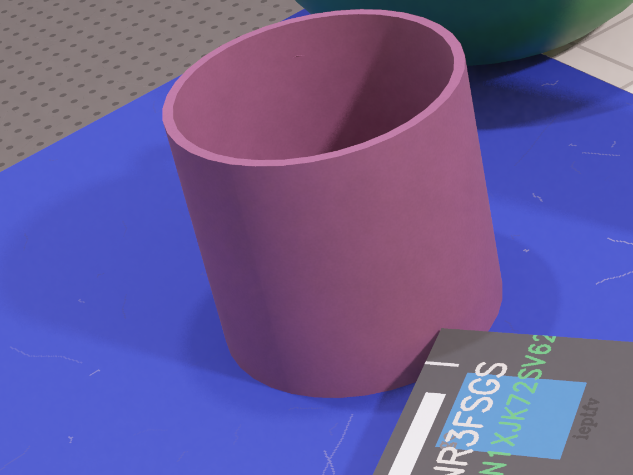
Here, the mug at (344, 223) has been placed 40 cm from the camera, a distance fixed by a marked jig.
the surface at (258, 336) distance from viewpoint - 43.1 cm
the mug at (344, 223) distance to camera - 40 cm
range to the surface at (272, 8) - 231.9 cm
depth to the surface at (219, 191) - 40.5 cm
